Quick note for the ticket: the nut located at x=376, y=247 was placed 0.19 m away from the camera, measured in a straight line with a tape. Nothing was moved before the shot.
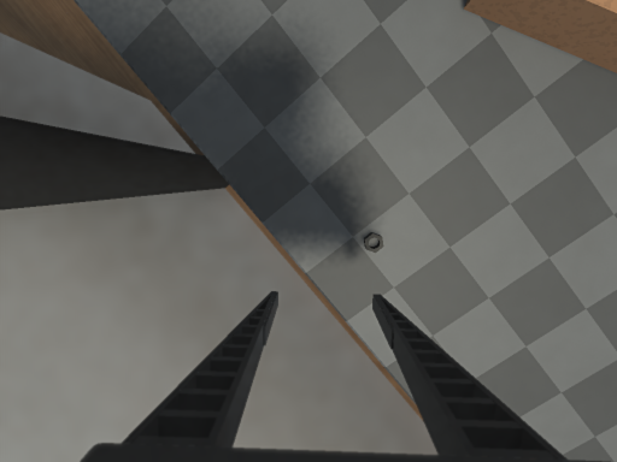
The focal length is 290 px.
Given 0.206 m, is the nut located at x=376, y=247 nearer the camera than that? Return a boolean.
True
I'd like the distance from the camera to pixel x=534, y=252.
0.189 m
